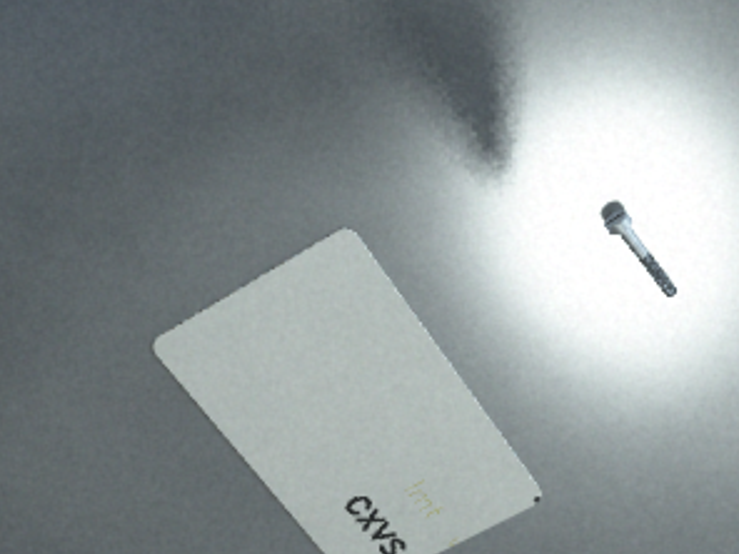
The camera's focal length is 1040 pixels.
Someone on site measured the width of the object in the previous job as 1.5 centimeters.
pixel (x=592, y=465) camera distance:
25 centimeters
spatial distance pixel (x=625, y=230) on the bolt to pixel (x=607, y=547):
9 centimeters
